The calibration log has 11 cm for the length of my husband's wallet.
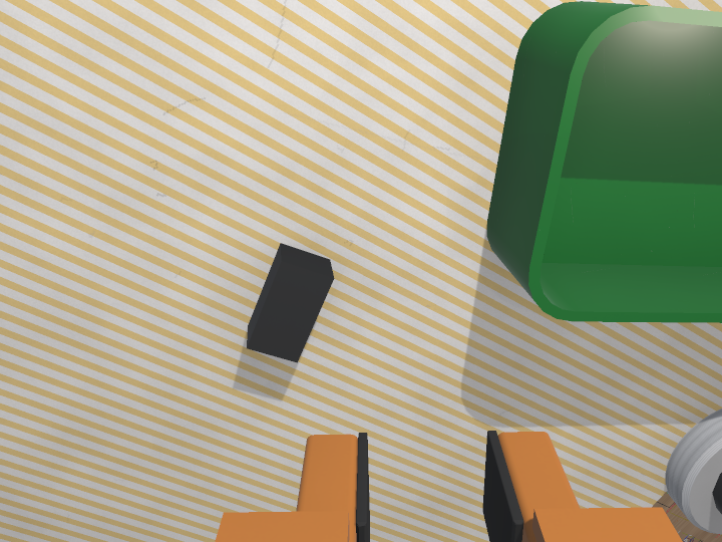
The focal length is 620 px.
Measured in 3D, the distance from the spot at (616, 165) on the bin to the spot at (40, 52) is 25 cm.
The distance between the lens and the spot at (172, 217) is 28 cm.
